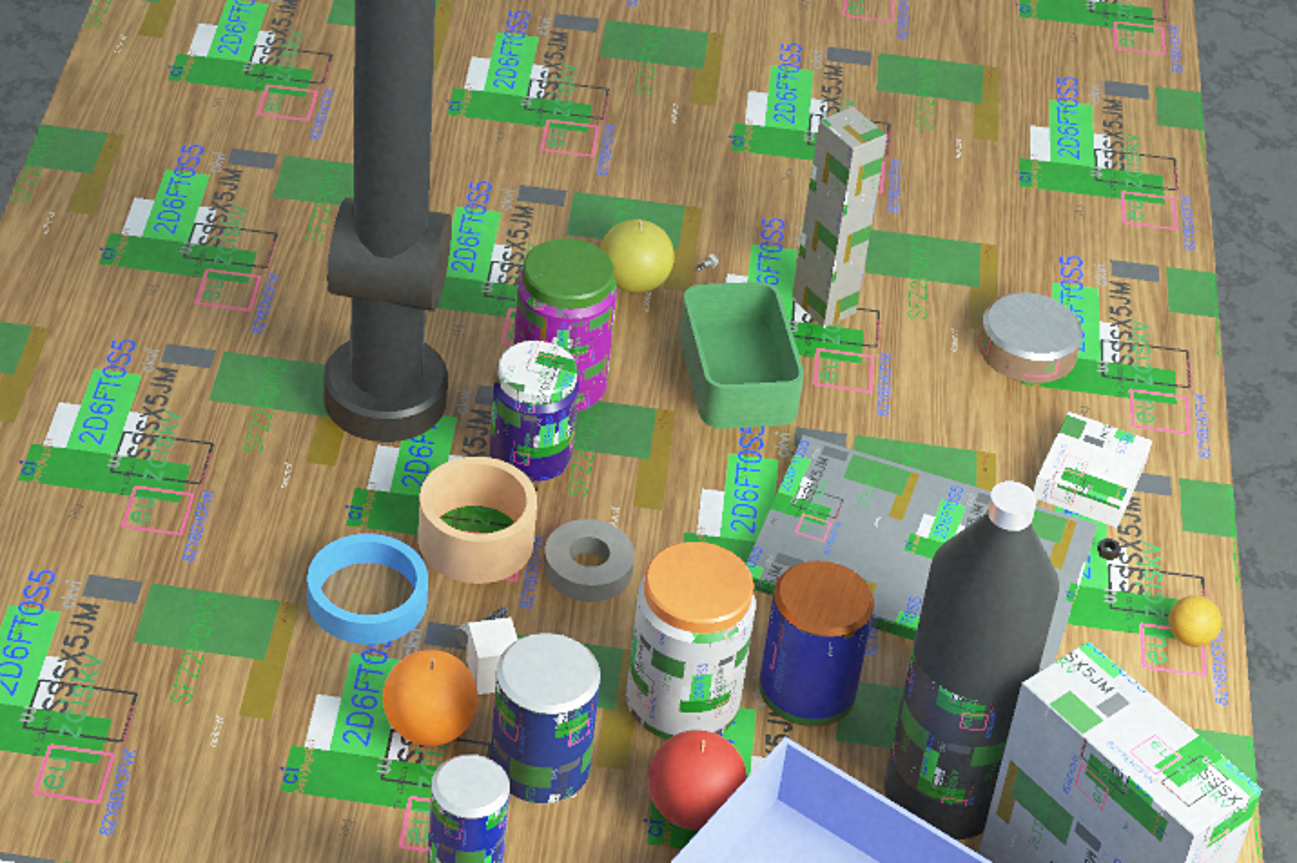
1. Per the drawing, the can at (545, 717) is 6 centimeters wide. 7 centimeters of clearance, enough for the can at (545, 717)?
yes
